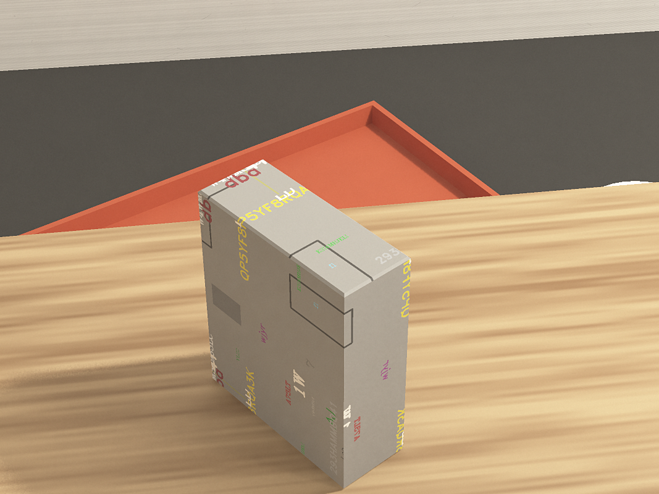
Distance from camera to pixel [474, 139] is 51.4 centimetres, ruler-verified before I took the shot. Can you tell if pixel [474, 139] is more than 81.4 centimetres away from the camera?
nope
